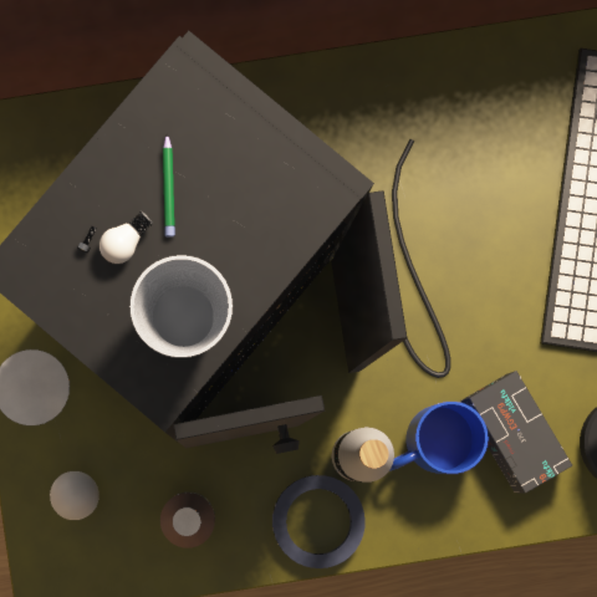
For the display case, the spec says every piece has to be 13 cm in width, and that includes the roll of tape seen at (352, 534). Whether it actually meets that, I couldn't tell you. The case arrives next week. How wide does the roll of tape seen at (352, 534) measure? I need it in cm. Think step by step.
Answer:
Distance from the camera ≈ 206.3 cm
Opposite edges: (286, 488), (351, 553)
Size in pixels = sqrt((351 - 286)^2 + (553 - 488)^2) = 92 px
Focal length ≈ 1780 px
Physical size = distance from the camera * size in pixels / focal length = 206.3 * 92 / 1780 = 10.7 cm
